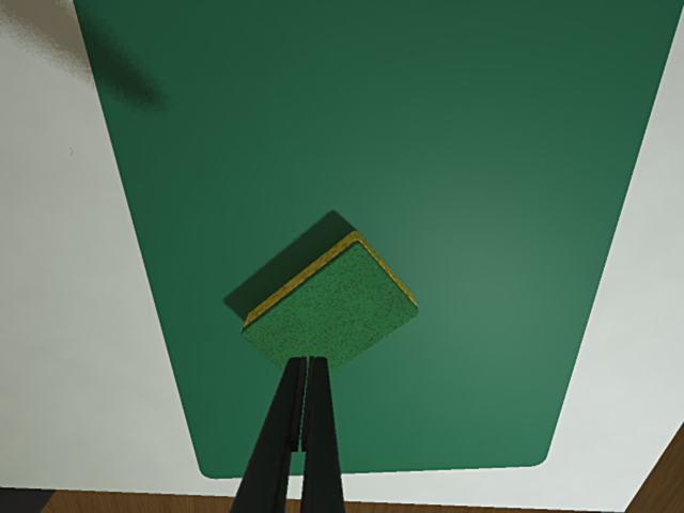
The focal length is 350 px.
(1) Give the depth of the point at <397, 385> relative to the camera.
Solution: That's 288 millimeters.
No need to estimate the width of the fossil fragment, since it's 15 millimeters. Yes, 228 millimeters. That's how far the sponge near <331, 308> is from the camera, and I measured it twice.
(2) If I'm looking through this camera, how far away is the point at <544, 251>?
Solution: 244 millimeters from the camera.
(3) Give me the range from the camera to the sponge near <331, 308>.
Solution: I'll go with the given 228 millimeters.
